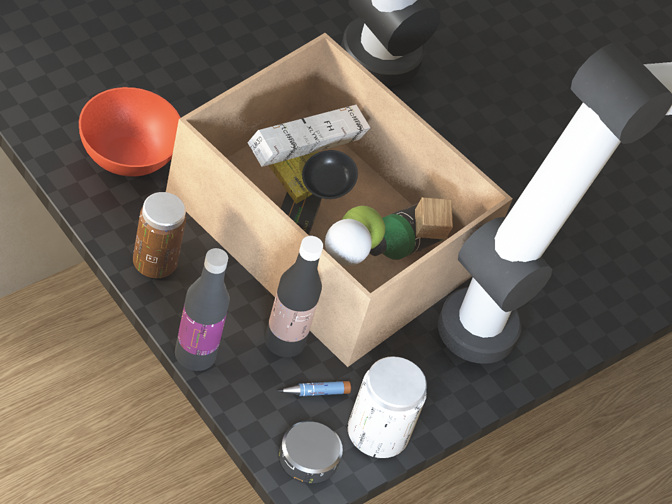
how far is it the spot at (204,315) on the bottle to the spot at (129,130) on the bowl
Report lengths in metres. The spot at (204,315) on the bottle and the spot at (129,130) on the bowl are 0.46 meters apart.
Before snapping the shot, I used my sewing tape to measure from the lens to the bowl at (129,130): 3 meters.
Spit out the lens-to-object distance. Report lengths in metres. The scene depth at the bowl at (129,130) is 3 meters.
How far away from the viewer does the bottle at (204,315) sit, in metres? The scene depth at the bottle at (204,315) is 2.65 meters.
